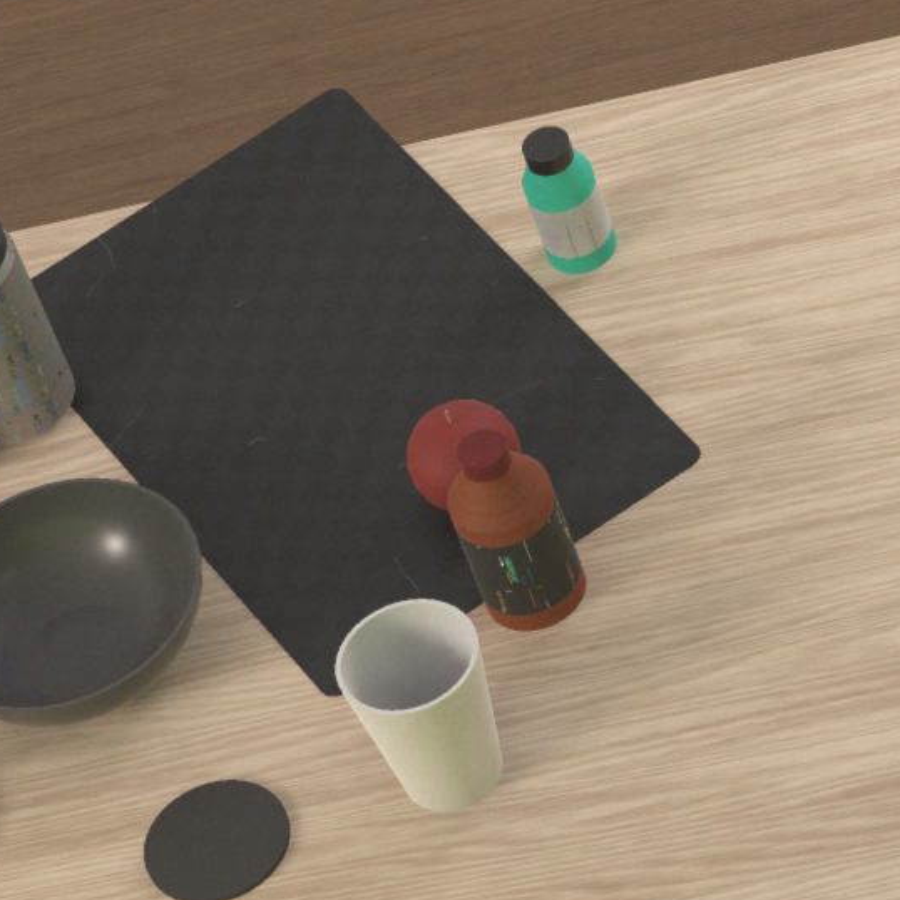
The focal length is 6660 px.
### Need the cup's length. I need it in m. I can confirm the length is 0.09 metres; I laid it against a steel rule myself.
0.09

